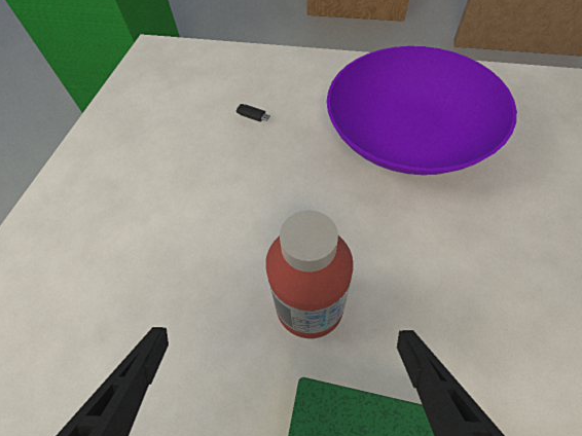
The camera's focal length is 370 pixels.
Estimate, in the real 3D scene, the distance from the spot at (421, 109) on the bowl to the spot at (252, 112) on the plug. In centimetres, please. 17.2 cm.
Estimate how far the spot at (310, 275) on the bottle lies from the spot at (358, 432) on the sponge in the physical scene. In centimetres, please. 9.3 cm.
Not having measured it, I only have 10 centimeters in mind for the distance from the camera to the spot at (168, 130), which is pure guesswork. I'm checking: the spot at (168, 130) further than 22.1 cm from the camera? Yes.
